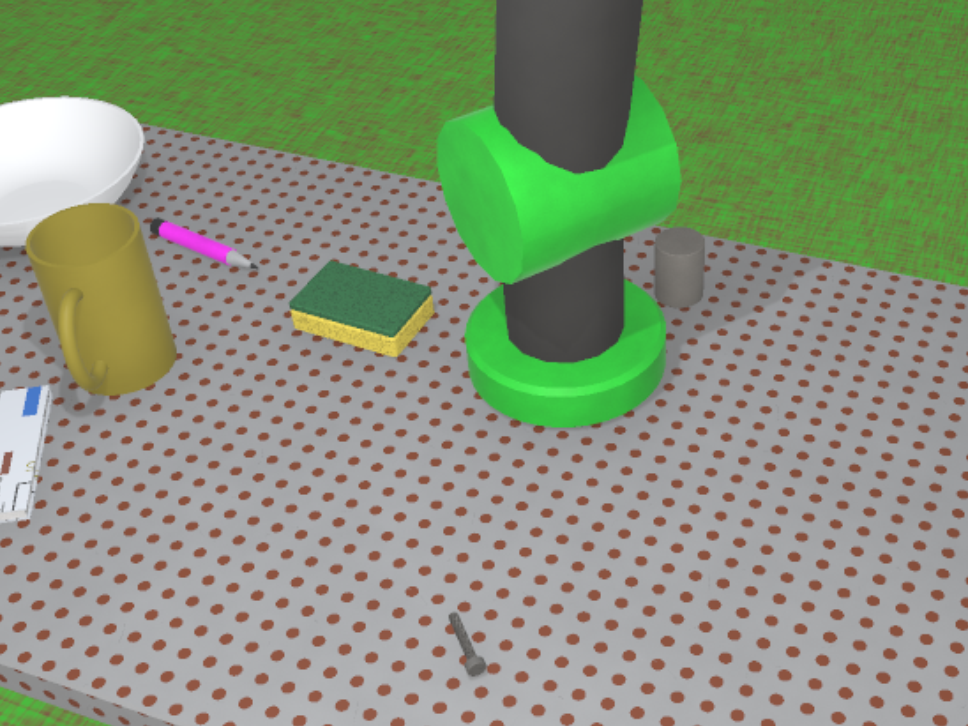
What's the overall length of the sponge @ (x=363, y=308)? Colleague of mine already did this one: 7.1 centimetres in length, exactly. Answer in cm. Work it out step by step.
Real size = 7.1 cm (given)
No estimate is needed, so the answer is 7.1 cm.
